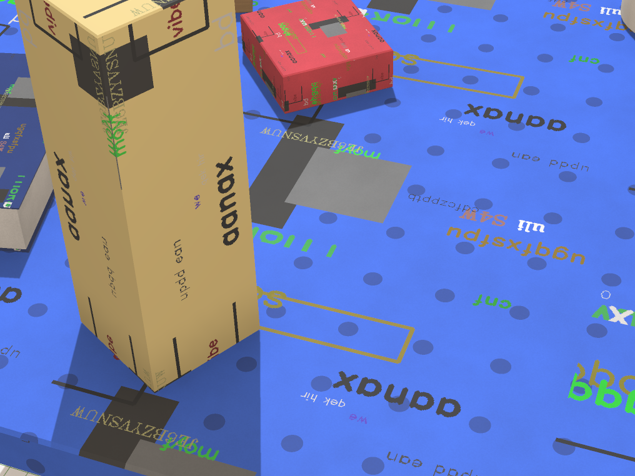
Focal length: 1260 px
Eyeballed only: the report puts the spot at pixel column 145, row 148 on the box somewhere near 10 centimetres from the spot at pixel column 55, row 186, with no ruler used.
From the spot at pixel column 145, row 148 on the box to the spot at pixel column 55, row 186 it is 8 centimetres.
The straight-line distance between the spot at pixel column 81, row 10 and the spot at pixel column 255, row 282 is 18 centimetres.
